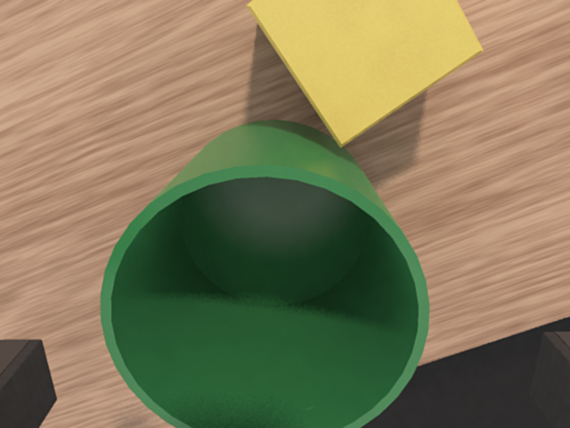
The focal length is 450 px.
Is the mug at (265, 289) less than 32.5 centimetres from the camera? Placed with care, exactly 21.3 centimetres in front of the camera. Yes
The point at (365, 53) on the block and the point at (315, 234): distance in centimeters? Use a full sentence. The straight-line distance between the point at (365, 53) on the block and the point at (315, 234) is 9.1 centimetres.
